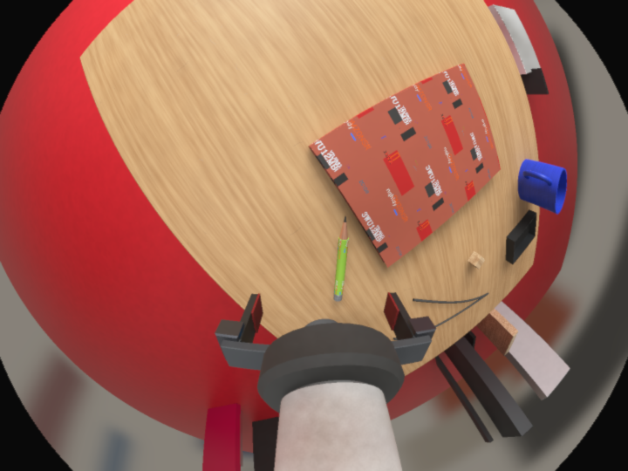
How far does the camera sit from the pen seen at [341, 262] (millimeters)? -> 223 millimetres.
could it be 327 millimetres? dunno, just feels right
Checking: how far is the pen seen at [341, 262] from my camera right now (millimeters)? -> 223 millimetres.
